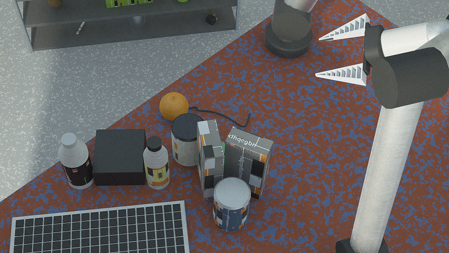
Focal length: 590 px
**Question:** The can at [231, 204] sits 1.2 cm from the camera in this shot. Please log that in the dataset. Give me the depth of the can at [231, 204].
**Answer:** It looks closer to 1.151m, so I'd double-check that 1.2 cm.

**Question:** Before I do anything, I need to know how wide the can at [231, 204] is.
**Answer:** ~0.071m.

